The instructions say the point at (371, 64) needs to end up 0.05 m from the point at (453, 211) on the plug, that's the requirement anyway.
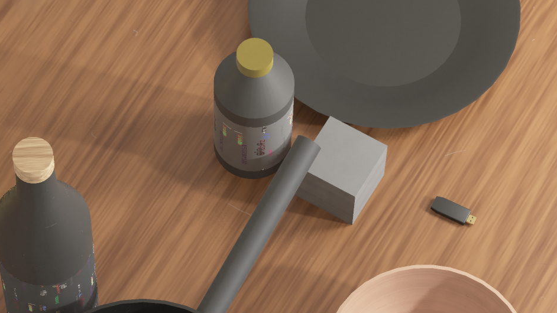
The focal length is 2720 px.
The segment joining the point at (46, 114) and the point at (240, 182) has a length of 0.18 m.
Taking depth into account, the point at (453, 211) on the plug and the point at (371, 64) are 0.16 m apart.
